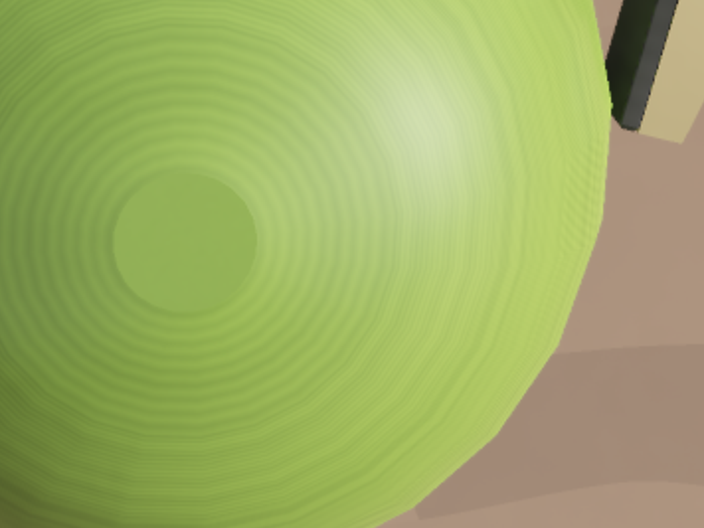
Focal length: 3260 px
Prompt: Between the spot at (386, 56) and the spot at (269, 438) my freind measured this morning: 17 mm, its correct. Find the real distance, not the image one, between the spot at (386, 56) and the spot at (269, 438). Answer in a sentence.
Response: In the real scene, the spot at (386, 56) and the spot at (269, 438) are separated by 17 mm, point to point.

